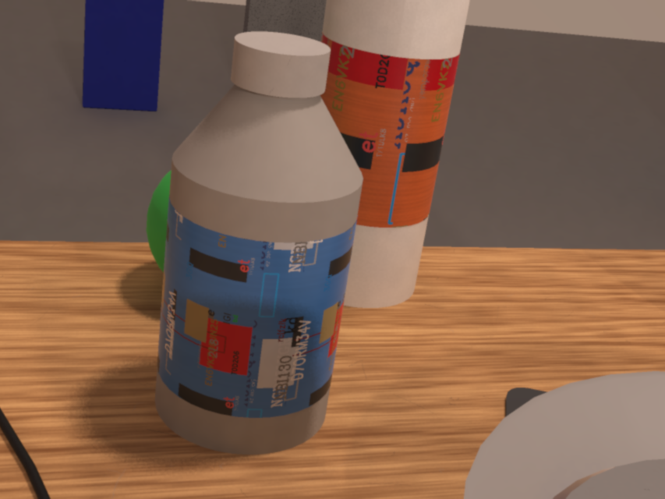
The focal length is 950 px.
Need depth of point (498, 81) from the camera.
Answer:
3822 mm.
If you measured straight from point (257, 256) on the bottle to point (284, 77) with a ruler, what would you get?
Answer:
55 mm.
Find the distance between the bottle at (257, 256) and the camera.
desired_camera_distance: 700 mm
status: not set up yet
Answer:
292 mm.
